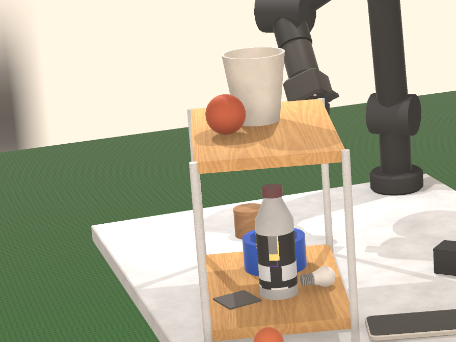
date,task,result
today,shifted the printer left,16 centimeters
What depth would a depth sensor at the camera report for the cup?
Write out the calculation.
True size ≈ 7.6 cm
Opposite edges: (228, 86), (282, 86)
Size in pixels = 282 - 228 = 54 px
Focal length ≈ 1390 px
Depth = focal length · true size / size in pixels = 1390 · 7.6 / 54 = 195.6 cm
